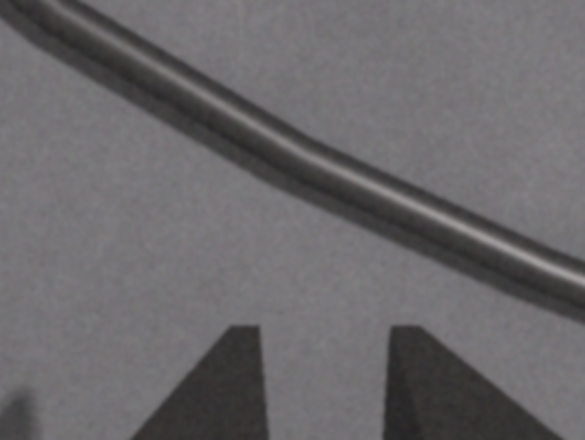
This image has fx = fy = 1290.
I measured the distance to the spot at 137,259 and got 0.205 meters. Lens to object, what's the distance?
0.205 meters from the camera.
